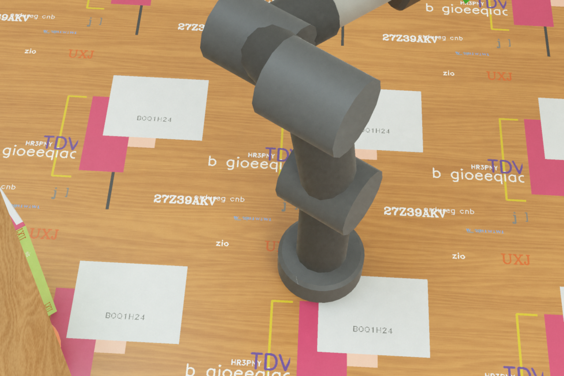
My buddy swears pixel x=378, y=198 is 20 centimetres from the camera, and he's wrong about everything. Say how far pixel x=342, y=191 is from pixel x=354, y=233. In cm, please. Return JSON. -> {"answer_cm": 16.9}
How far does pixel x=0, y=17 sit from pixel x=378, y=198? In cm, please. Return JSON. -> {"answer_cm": 53.4}
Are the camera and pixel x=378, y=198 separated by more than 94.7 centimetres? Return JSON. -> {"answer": true}
